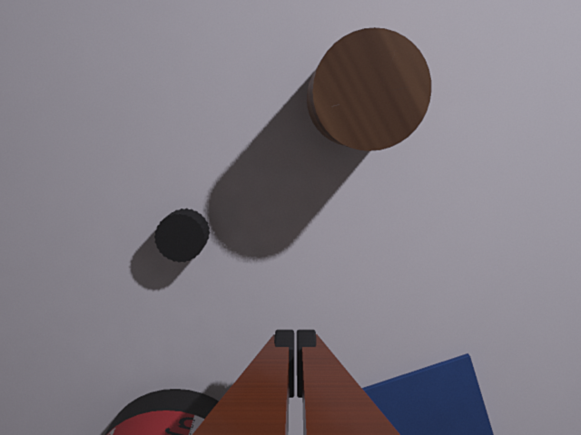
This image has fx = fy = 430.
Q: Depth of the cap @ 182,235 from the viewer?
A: 16.2 cm
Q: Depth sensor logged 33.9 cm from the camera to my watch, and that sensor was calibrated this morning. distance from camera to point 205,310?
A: 18.1 cm
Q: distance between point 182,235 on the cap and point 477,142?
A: 11.9 cm
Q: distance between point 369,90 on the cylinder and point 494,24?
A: 6.7 cm
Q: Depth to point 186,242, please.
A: 16.3 cm
